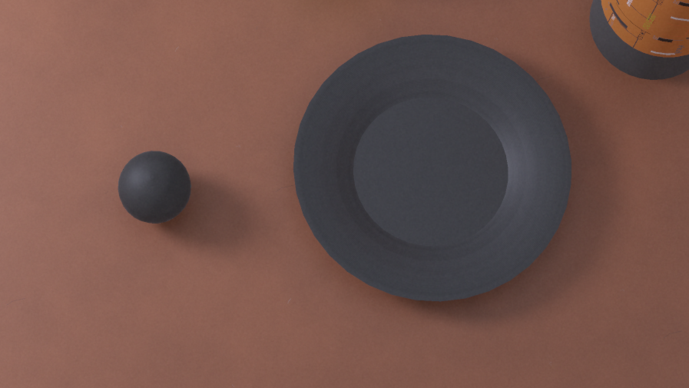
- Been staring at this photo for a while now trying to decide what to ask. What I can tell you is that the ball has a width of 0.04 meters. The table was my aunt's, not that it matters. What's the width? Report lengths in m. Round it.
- You said it's 0.04 meters.
